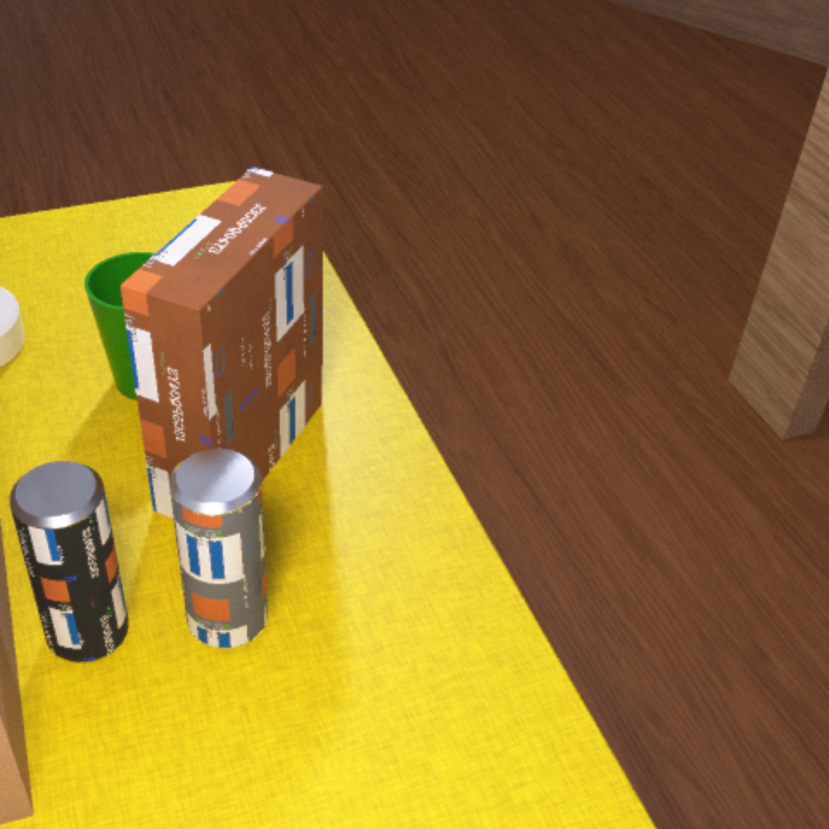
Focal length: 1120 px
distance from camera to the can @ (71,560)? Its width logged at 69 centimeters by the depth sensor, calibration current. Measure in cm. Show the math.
69 centimeters can't be right, so I'll go by the picture.
Actual size: about 5.0 cm
Edges: (28, 572), (114, 551)
Size in the image = sqrt((114 - 28)^2 + (572 - 551)^2) = 89 px
Depth = focal length * actual size / size in the image = 1120 * 5.0 / 89 = 62.9 cm
